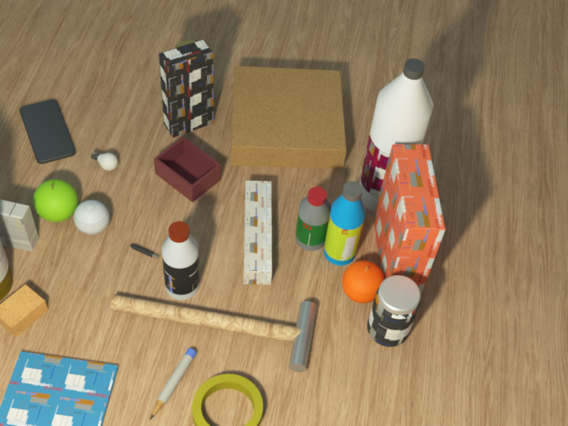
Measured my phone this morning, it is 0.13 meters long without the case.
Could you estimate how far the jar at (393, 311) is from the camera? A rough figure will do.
Approximately 1.22 meters.

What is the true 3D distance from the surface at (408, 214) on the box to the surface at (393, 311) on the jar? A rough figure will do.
Straight line: 0.14 meters.

